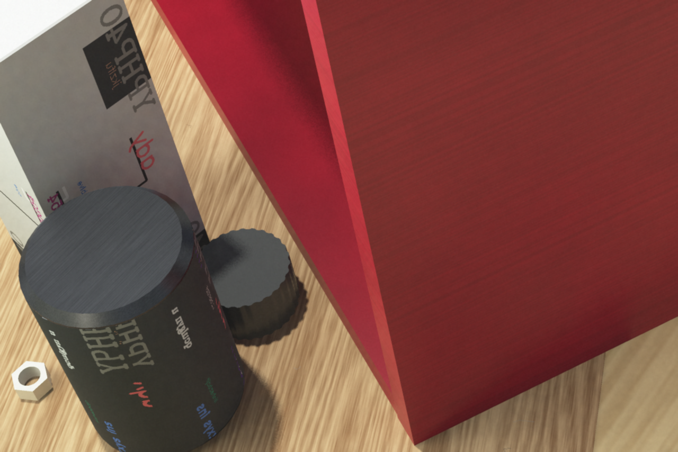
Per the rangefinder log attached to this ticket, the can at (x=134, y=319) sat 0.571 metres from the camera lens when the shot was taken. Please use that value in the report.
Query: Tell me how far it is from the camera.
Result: 0.571 metres.
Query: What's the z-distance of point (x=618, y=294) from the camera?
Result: ~0.623 metres.
